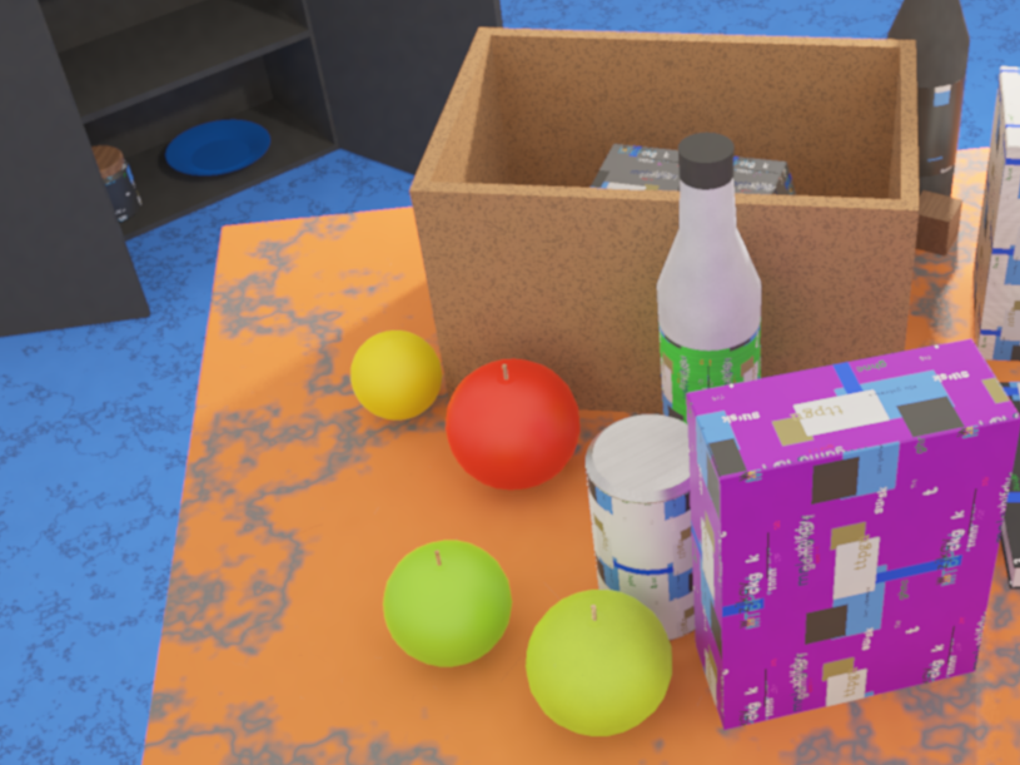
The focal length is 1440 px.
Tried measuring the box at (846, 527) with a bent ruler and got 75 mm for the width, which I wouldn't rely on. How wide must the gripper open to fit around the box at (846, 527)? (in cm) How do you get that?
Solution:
Distance from the camera ≈ 72.2 cm
Opposite edges: (692, 564), (1005, 504)
Apparent size = √((1005 - 692)² + (564 - 504)²) = 319 px
Real size = distance from the camera · apparent size / focal length = 72.2 · 319 / 1440 = 16.0 cm
